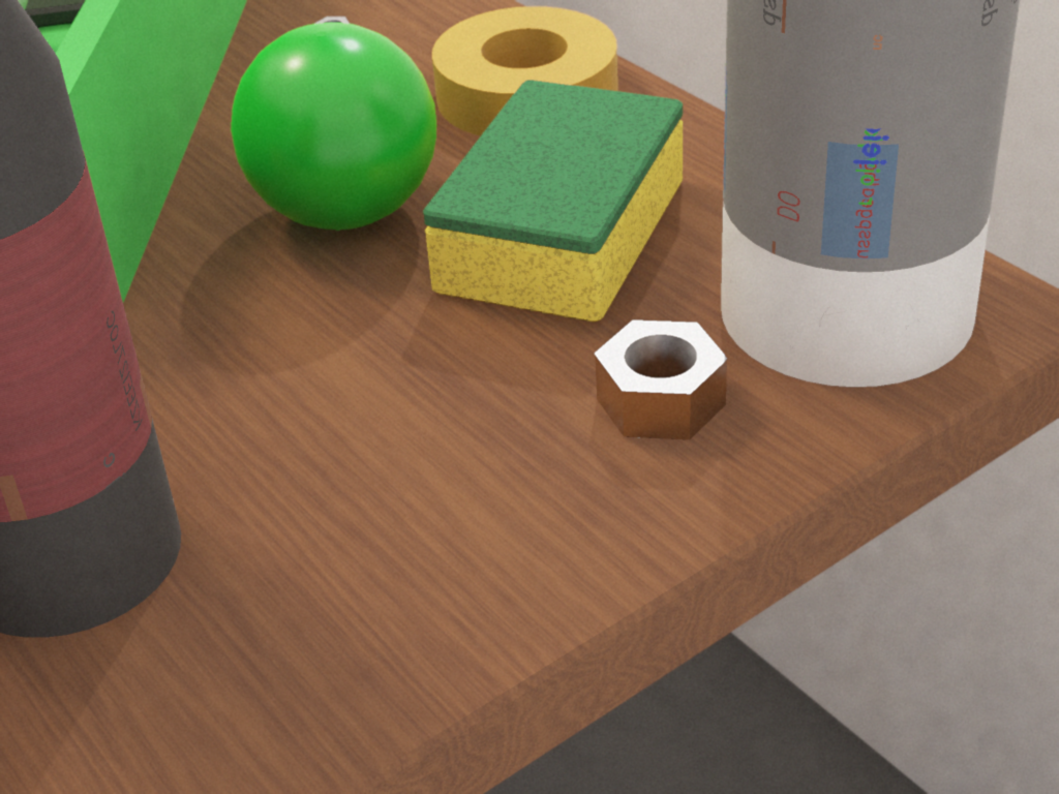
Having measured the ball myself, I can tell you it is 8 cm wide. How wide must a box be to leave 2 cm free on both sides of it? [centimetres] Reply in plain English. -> That comes to 12 cm.
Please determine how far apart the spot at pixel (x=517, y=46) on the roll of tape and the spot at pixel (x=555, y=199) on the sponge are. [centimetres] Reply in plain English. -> It comes to 17.5 cm.
